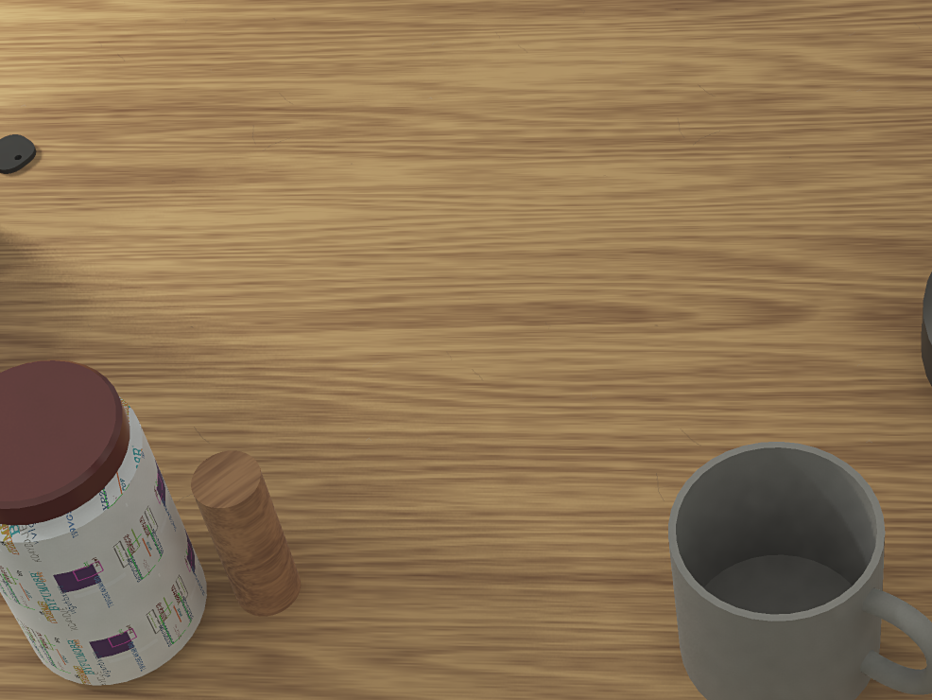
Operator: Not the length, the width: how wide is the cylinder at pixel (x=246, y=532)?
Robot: 28mm
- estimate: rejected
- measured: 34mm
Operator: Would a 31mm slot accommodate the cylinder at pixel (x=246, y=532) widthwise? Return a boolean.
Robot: false
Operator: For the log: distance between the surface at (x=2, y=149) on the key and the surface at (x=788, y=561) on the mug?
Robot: 610mm
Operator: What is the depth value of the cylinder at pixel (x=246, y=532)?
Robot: 981mm
